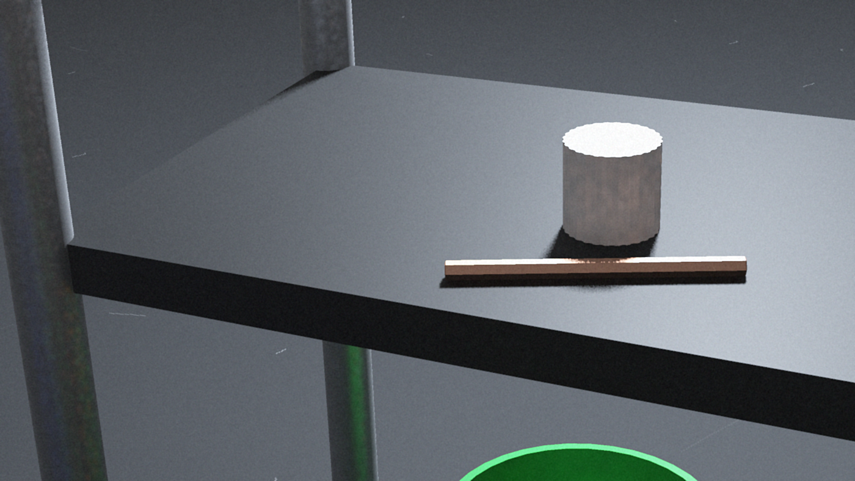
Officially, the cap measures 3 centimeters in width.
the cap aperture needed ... 3 centimeters
